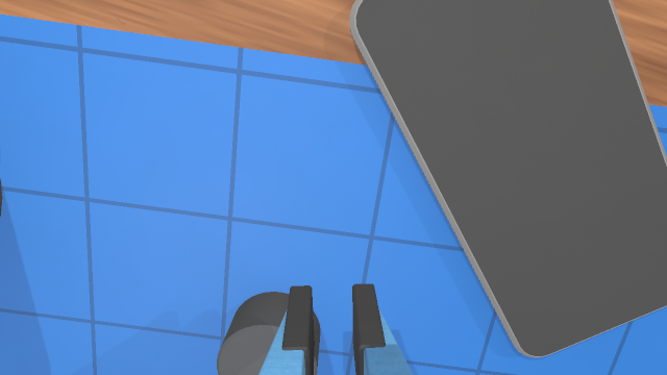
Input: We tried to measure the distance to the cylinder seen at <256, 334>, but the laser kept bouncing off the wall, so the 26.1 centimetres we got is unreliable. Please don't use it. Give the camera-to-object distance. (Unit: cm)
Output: ~14.6 centimetres
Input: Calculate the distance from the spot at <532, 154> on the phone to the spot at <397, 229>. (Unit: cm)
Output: ~5.3 centimetres
